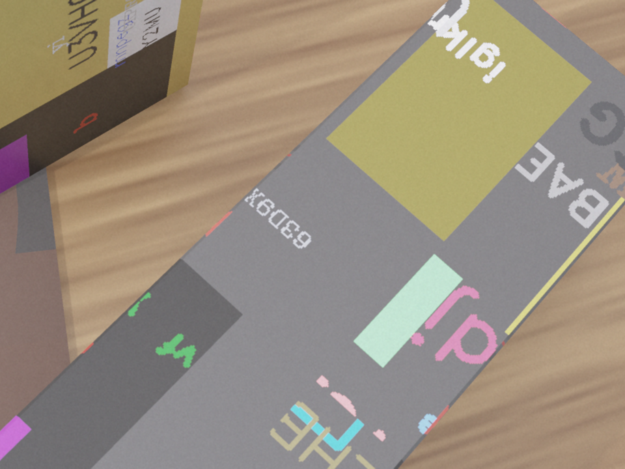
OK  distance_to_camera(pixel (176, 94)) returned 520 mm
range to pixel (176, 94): 520 mm
